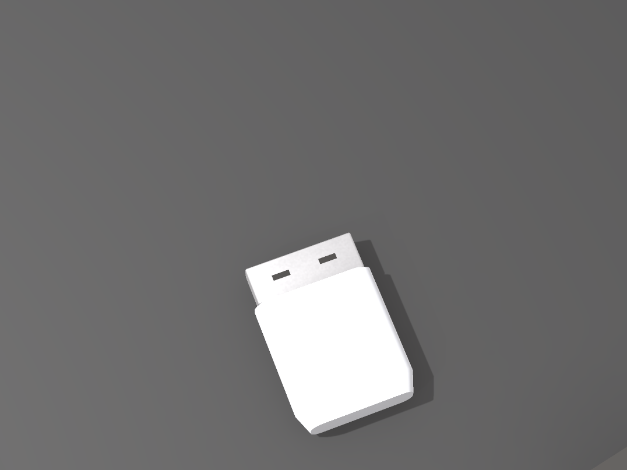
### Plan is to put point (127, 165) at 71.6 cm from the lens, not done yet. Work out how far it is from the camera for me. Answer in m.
Approximately 0.456 m.

